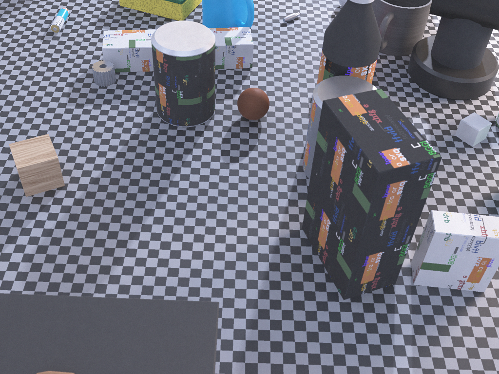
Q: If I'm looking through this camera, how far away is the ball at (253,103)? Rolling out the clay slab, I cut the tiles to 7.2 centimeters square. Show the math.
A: Actual span ≈ 3.9 cm
Edge pixels: (237, 103), (269, 103)
Apparent span = 269 - 237 = 32 px
Focal length ≈ 600 px
Depth = focal length · actual span / apparent span = 600 · 3.9 / 32 = 73.1 cm
